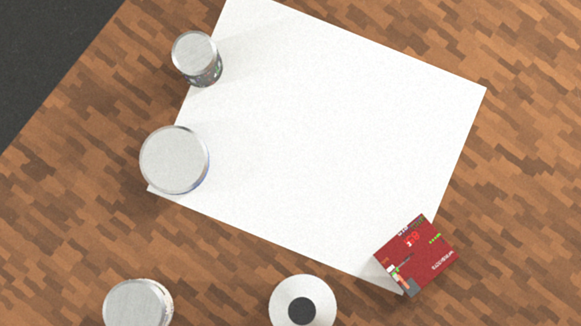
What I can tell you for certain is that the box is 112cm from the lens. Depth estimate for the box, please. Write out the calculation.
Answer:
Depth ~ 112.0 cm (from the question)
There's nothing to calculate: the depth is 112.0 cm.
